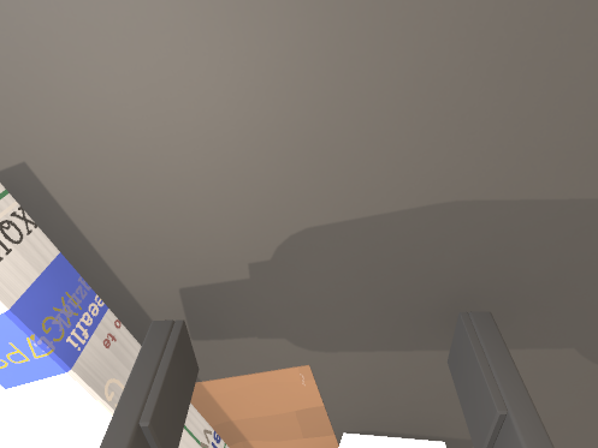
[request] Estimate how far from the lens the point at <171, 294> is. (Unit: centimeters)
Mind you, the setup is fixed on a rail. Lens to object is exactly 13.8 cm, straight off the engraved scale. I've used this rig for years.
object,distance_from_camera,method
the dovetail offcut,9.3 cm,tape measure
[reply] 13.8
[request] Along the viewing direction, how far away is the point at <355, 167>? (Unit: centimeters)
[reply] 11.2
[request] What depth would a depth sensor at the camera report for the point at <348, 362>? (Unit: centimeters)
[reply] 15.2
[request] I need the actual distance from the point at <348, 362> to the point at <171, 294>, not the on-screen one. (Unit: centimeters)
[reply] 6.6
